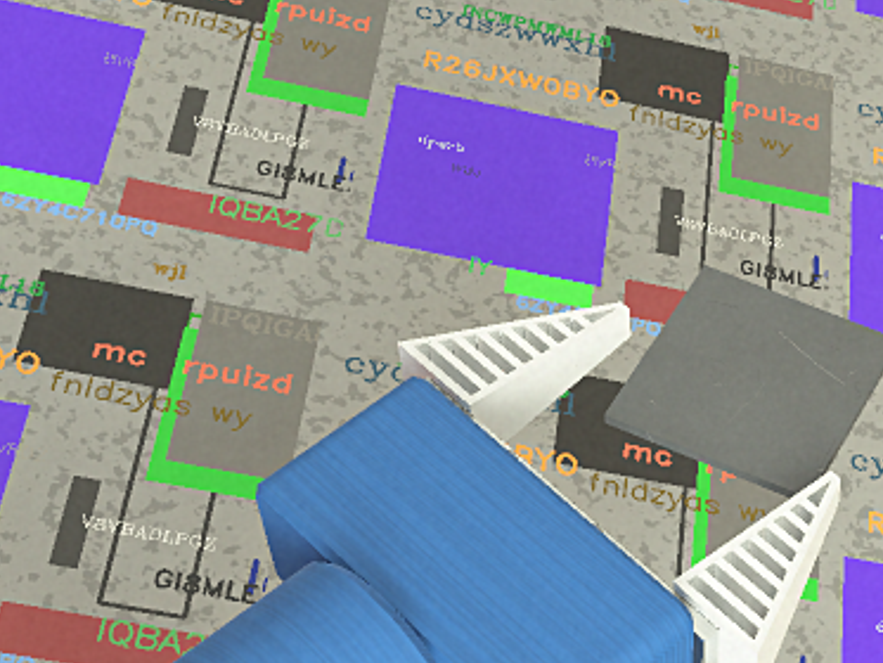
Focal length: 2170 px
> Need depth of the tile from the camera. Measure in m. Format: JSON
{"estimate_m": 0.63}
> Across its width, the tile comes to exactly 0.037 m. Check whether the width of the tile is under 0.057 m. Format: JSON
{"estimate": true}
